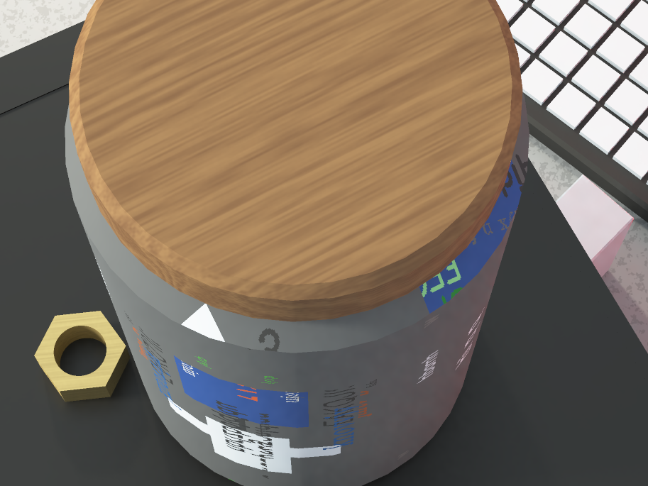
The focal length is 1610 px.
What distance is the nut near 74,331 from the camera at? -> Depth: 398 millimeters.
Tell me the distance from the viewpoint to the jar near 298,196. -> I'd estimate 261 millimeters.
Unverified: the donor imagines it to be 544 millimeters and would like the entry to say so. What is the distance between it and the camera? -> I'd say 261 millimeters.
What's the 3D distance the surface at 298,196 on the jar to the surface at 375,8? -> It's about 37 millimeters.
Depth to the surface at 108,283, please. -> About 300 millimeters.
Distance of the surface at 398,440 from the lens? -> Close to 357 millimeters.
